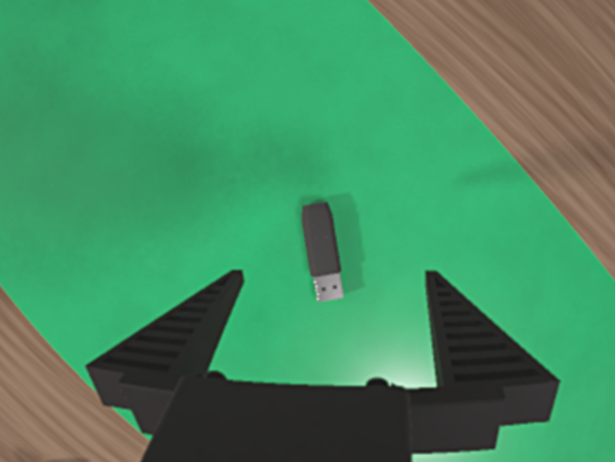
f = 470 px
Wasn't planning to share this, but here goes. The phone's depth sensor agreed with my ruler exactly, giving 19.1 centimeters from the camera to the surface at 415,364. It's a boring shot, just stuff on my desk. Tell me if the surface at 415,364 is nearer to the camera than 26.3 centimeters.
Yes
